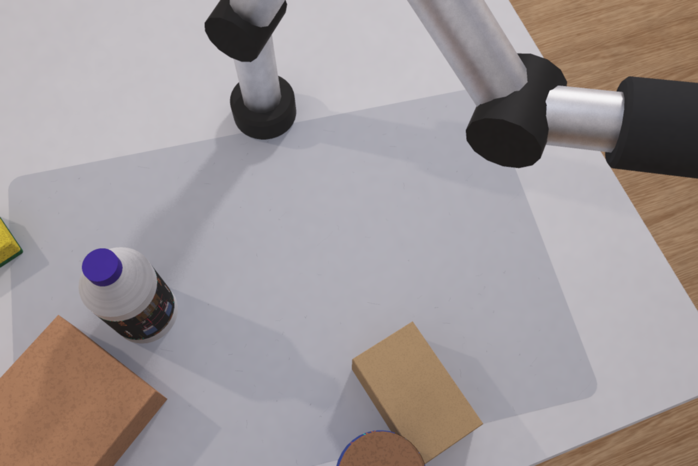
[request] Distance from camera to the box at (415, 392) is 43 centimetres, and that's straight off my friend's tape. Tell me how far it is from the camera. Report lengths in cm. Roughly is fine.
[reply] Depth: 43 centimetres.
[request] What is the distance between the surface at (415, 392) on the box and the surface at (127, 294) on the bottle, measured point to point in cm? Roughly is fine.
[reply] I get 20 centimetres.
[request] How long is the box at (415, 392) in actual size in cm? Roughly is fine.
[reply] 8 centimetres.
